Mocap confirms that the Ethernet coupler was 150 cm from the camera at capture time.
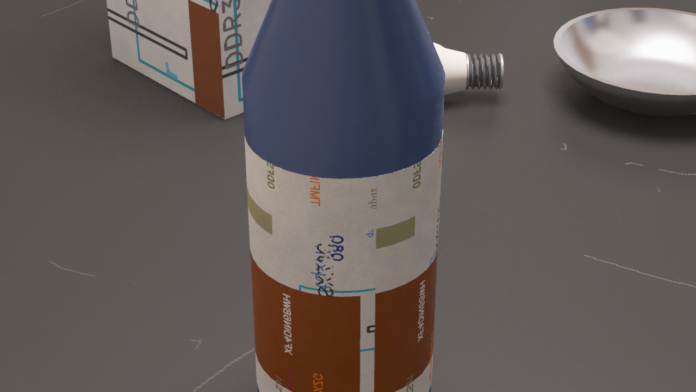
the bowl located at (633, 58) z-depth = 59.3 cm
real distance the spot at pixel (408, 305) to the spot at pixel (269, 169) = 5.6 cm
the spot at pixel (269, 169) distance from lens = 31.5 cm
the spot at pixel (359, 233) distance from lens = 31.6 cm
